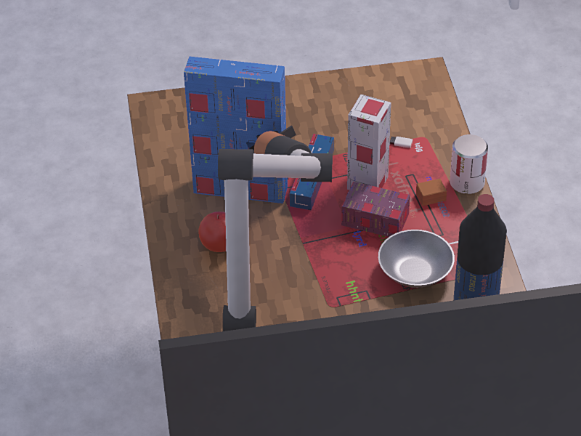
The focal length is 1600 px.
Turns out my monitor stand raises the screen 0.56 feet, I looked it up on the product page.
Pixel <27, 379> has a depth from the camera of 13.1 feet.
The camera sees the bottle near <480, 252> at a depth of 9.7 feet.
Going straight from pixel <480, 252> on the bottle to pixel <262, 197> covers 1.9 feet.
